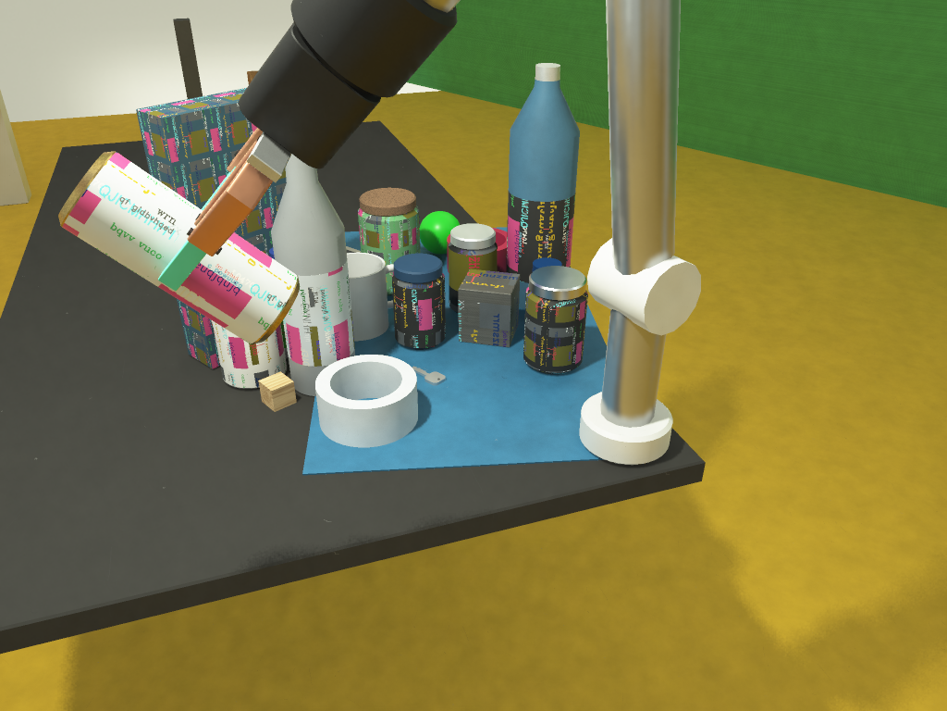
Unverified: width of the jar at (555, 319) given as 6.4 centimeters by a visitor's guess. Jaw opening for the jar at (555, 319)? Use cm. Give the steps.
Depth ~ 89.7 cm
Opposite edges: (525, 318), (585, 321)
Span in the image = sqrt((585 - 525)**2 + (321 - 318)**2) = 60 px
Focal length ~ 780 px
True span = depth * span in the image / focal length = 89.7 * 60 / 780 = 6.9 cm
